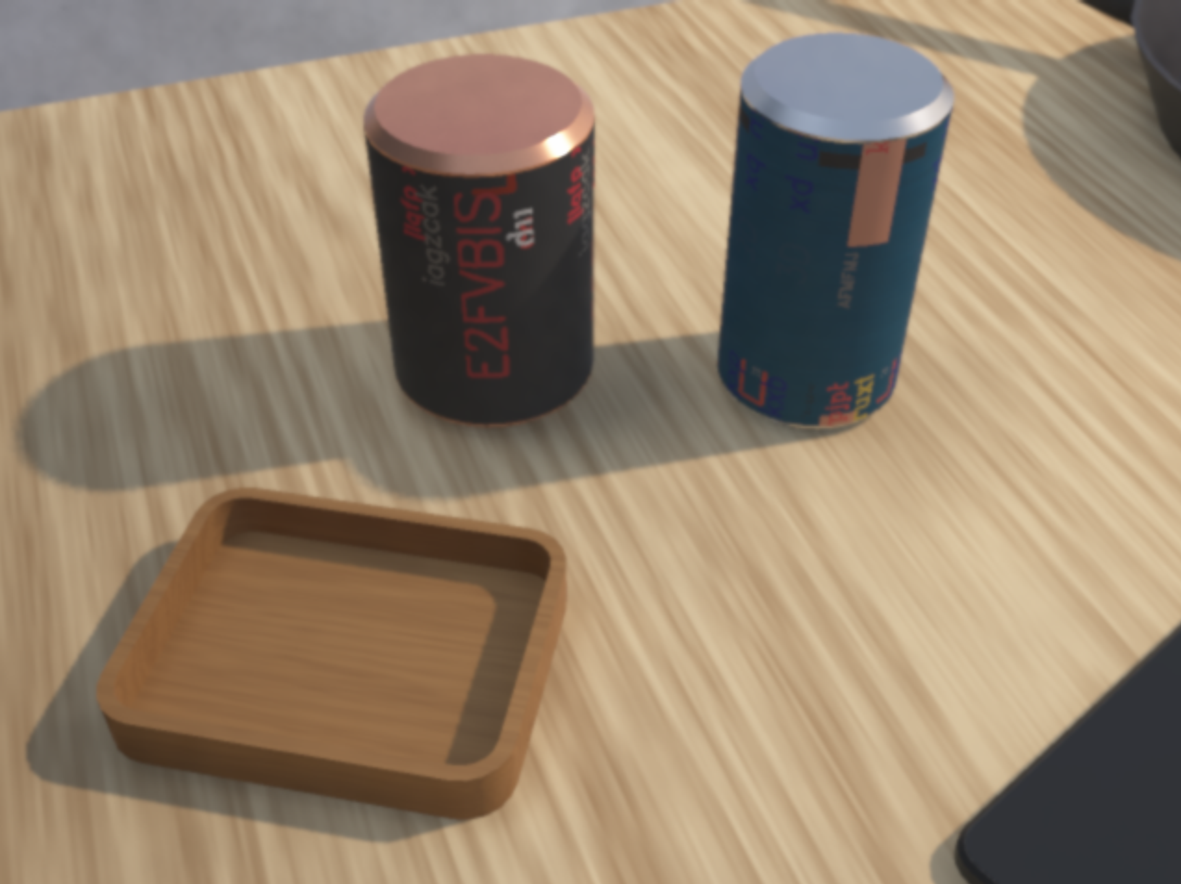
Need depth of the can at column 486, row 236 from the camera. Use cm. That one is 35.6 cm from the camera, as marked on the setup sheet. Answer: The answer is 35.6 cm.
